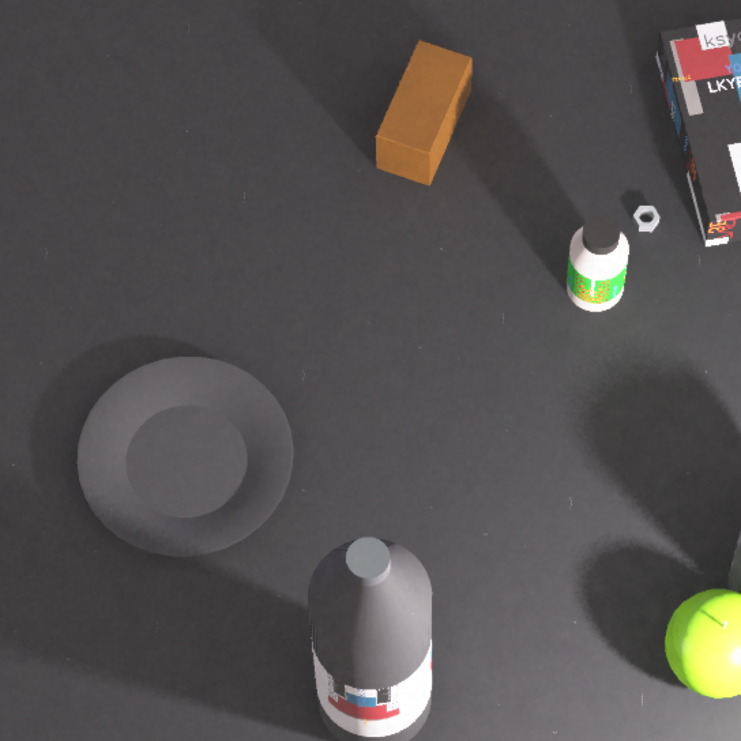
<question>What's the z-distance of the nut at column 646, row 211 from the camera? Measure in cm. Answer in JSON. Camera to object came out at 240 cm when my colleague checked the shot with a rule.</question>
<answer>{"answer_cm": 240}</answer>
